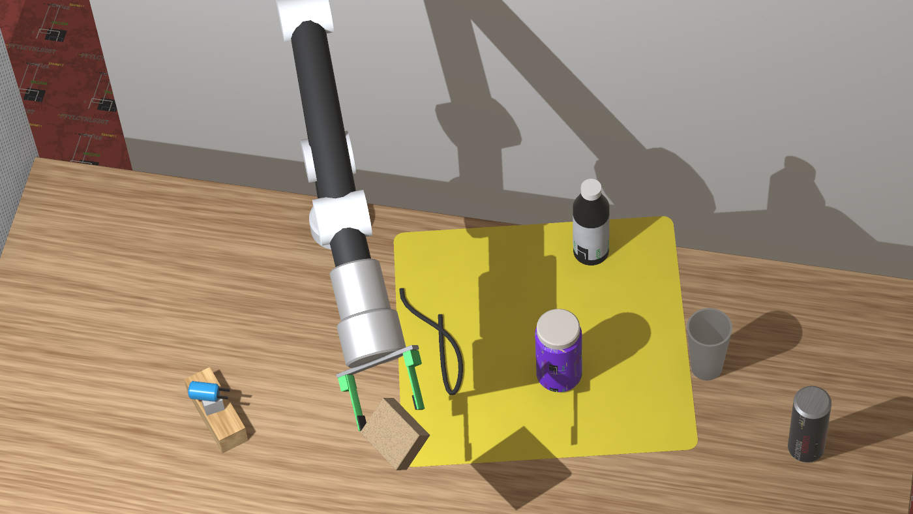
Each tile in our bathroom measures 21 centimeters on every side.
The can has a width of 5 centimeters.
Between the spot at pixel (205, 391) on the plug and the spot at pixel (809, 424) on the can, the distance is 86 centimeters.
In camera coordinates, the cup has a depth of 382 centimeters.
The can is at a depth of 364 centimeters.
